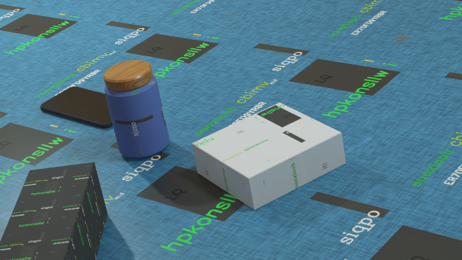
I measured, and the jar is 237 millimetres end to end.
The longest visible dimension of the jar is 237 millimetres.
